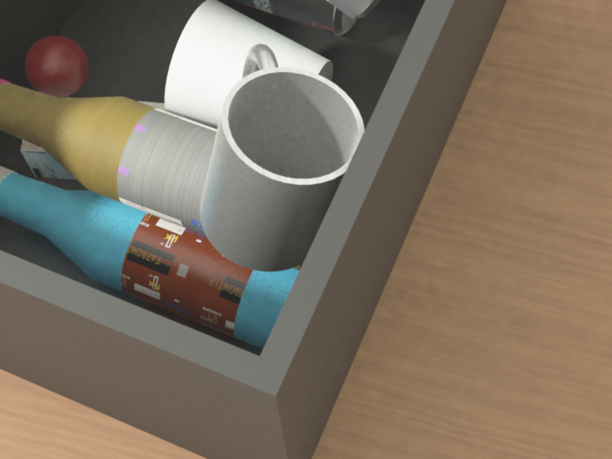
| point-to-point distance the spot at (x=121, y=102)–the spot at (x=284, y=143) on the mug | 12 centimetres |
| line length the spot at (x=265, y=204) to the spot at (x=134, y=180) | 13 centimetres |
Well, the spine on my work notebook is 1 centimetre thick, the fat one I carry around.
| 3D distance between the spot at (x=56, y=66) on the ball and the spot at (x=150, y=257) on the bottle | 14 centimetres |
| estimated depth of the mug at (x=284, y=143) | 55 centimetres |
